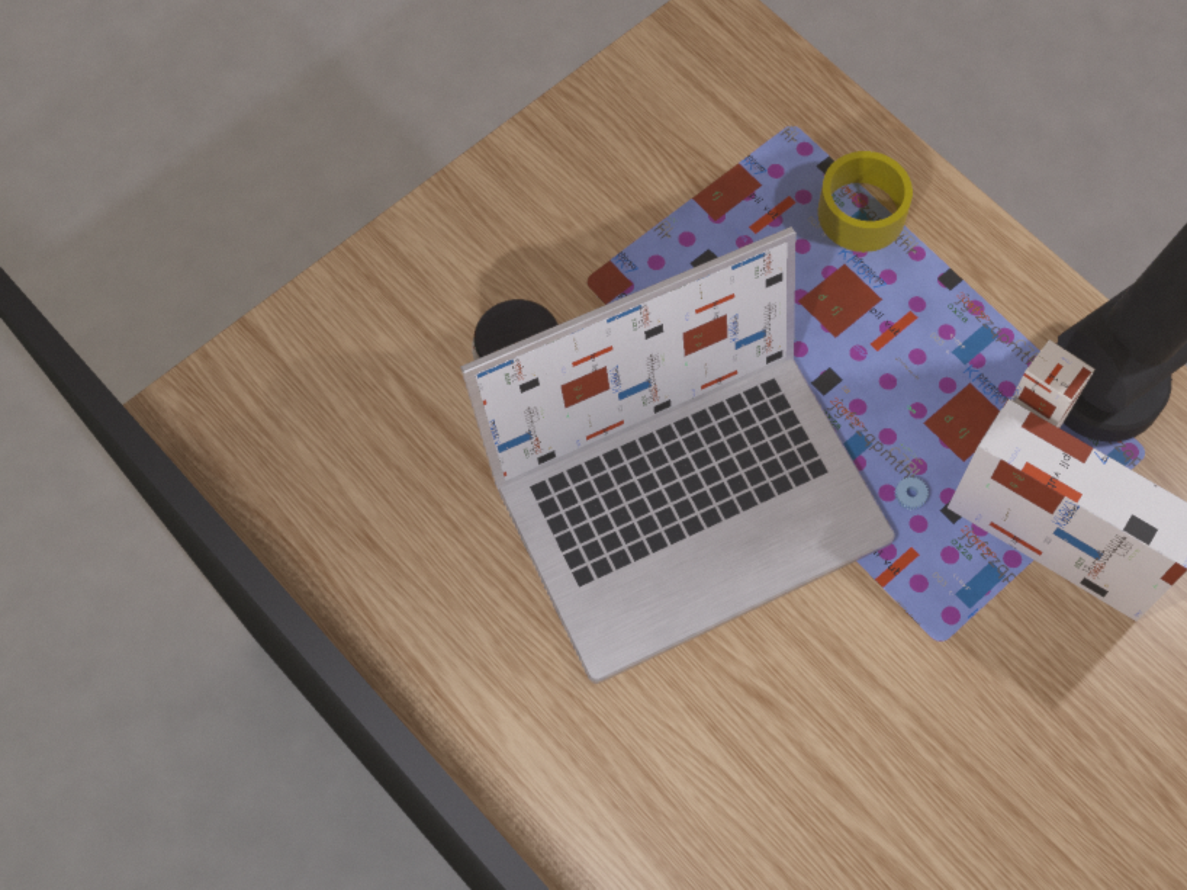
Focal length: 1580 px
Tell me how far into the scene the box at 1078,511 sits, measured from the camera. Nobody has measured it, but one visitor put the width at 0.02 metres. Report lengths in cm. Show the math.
Real span: about 20.2 cm
Edge pixels: (975, 453), (1182, 574)
Span in the image = sqrt((1182 - 975)^2 + (574 - 453)^2) = 240 px
Depth = focal length * real span / span in the image = 1580 * 20.2 / 240 = 133.0 cm
